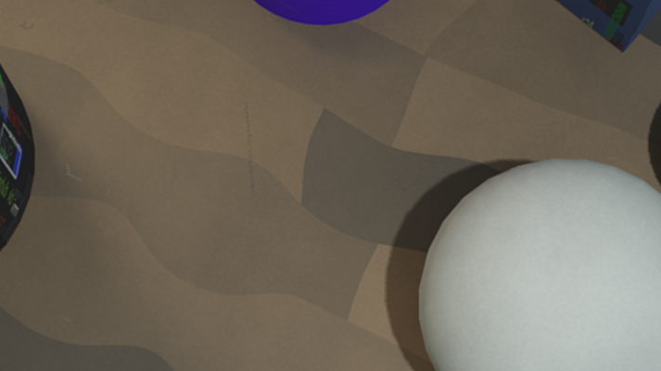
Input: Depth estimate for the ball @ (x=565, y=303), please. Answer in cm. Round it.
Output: 34cm
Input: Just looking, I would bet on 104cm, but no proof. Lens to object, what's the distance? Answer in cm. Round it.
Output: 34cm
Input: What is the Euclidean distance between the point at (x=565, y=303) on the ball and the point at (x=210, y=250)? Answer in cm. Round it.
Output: 11cm
